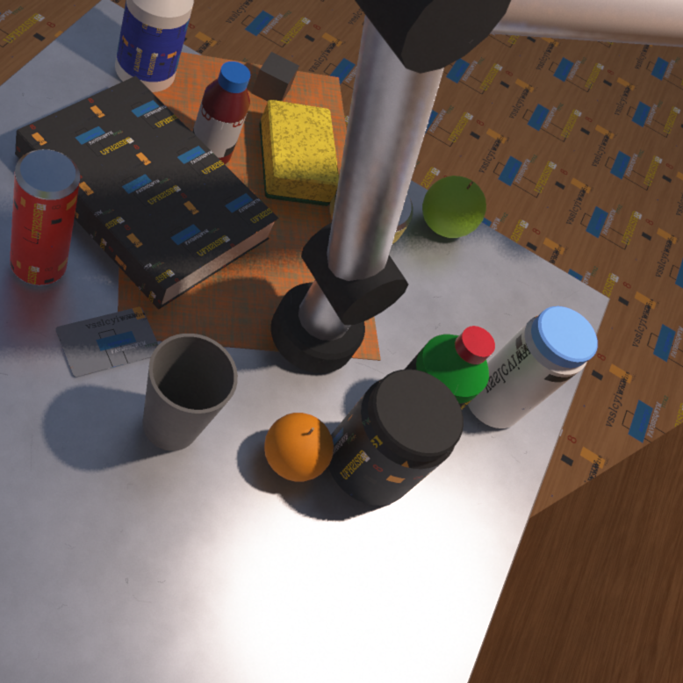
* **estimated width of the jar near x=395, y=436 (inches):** 3.2
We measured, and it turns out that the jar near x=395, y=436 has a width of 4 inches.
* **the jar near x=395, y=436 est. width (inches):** 4
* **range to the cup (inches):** 37.7
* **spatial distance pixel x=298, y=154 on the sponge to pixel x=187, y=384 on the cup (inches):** 15.4
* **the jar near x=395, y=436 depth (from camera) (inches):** 34.2
